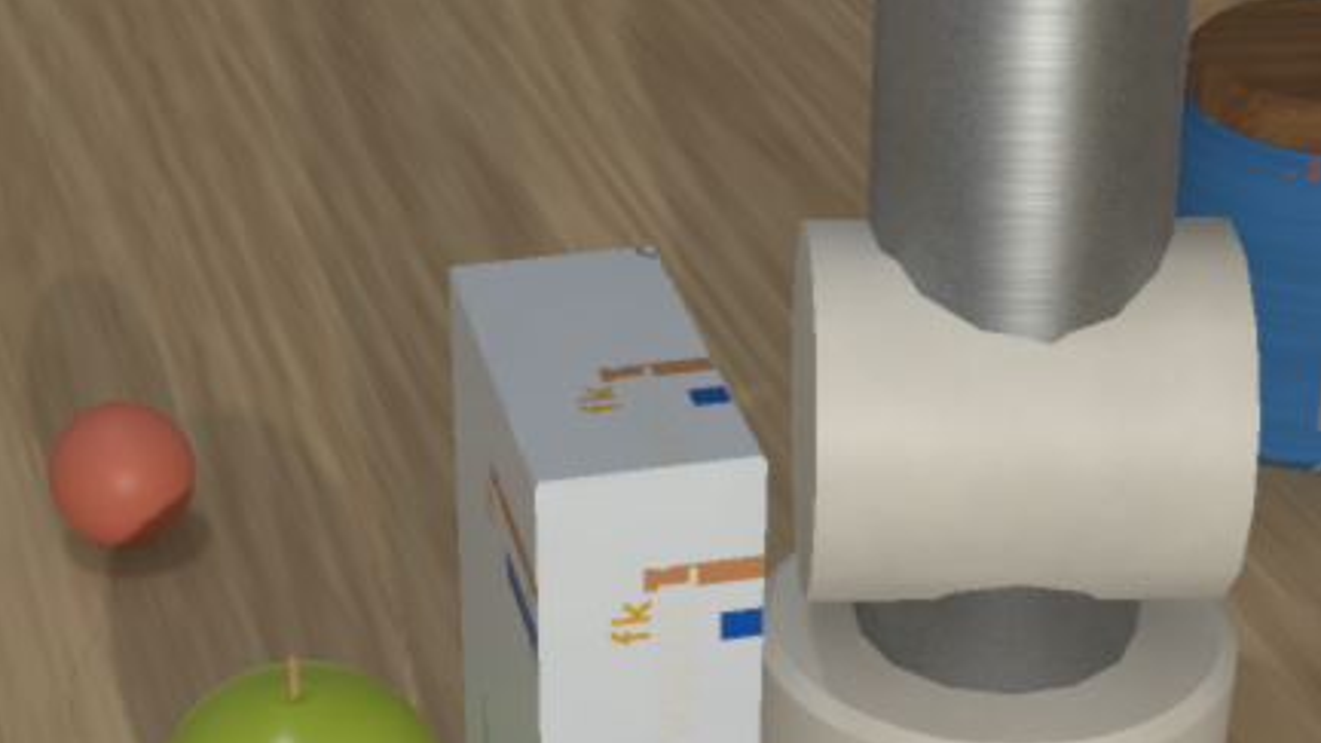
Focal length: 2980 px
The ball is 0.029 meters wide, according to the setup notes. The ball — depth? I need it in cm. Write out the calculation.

True size = 2.9 cm (your figure)
Opposite edges: (50, 473), (194, 473)
Apparent size = 194 - 50 = 144 px
Depth = focal length * true size / apparent size = 2980 * 2.9 / 144 = 60.0 cm
